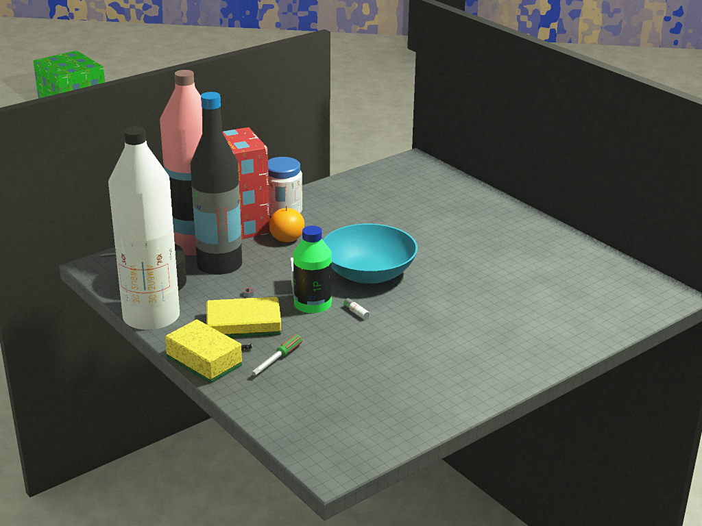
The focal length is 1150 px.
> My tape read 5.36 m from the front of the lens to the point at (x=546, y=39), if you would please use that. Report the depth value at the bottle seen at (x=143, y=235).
1.77 m.
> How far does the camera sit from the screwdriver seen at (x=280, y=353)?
1.78 m.
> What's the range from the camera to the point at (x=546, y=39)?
5.36 m.
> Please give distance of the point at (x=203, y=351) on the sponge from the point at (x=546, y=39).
3.98 m.
